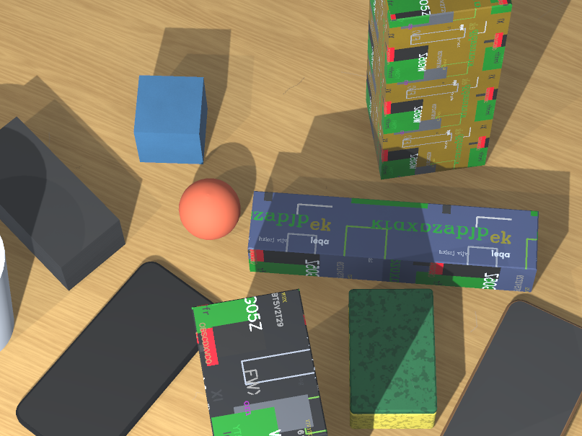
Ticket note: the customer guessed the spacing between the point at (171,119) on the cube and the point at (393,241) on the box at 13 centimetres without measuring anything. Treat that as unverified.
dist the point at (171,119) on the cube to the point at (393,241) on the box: 17.7 centimetres
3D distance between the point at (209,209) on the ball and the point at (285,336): 19.3 centimetres
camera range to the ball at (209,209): 121.4 centimetres
